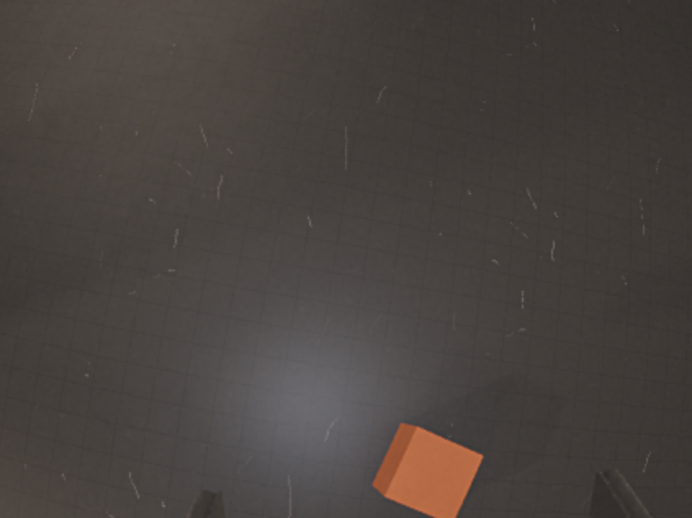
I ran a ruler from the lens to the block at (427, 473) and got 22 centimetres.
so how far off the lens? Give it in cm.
22
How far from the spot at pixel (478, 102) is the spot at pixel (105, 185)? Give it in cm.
20
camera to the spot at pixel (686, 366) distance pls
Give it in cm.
28
